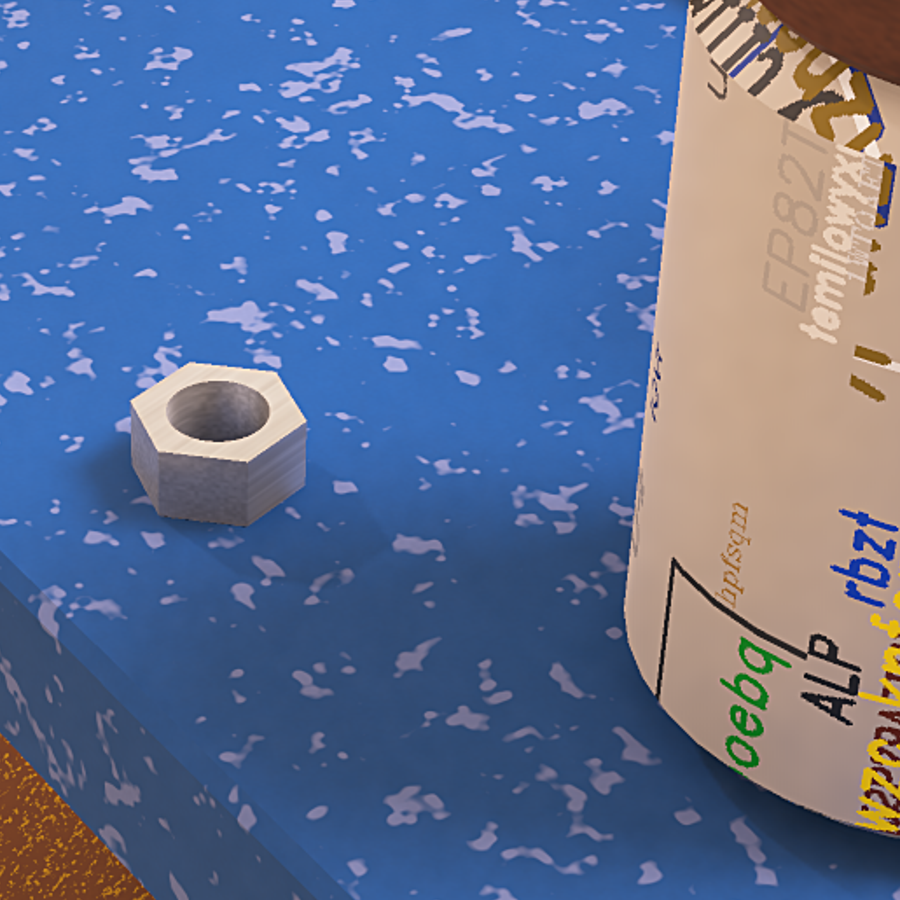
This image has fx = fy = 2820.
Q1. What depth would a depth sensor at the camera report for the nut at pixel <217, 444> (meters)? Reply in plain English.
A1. Close to 0.342m.

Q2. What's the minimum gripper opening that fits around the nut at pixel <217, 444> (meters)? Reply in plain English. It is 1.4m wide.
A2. About 0.021m, going by the photo. Is 1.4m a typo?

